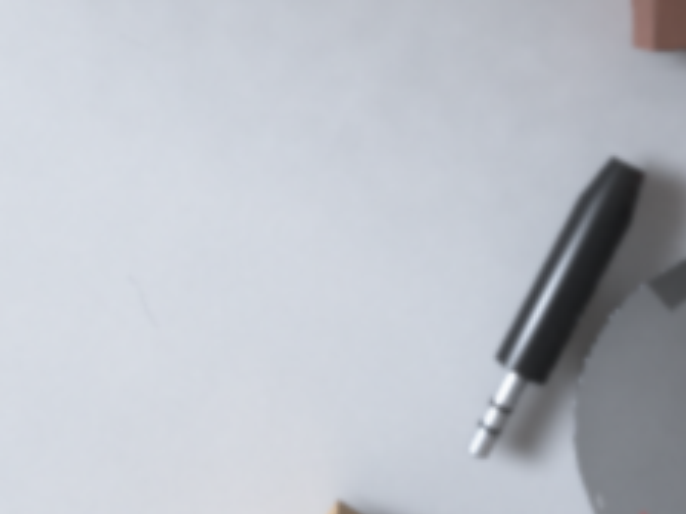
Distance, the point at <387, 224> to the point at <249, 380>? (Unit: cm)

3.1

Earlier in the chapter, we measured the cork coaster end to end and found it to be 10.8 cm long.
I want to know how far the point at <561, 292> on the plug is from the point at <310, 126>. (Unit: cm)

4.2

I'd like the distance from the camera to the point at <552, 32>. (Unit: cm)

15.8

